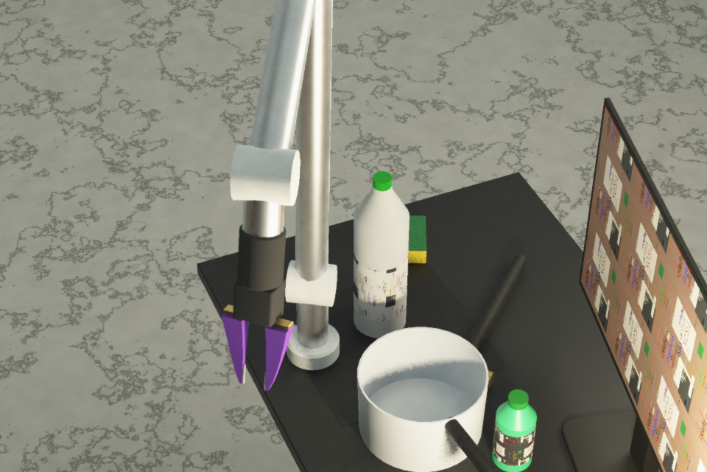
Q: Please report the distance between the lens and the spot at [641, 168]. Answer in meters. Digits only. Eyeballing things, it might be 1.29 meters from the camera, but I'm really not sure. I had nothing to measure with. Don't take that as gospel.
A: 2.09
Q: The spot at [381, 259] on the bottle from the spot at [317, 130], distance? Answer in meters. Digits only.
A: 0.29
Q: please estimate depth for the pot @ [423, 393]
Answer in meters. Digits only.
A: 2.43
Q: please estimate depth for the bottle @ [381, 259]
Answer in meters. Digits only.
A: 2.41
